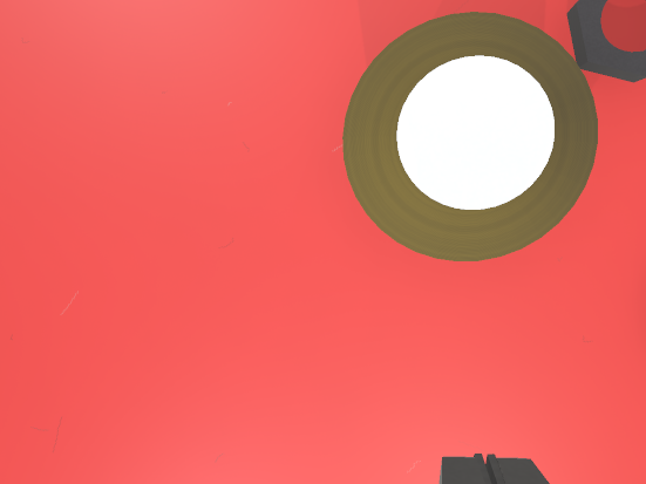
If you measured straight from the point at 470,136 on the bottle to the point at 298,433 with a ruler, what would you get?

~222 millimetres

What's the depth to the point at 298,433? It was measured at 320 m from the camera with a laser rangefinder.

About 324 millimetres, going by the photo. Is 320 m a typo?

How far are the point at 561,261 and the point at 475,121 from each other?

~176 millimetres

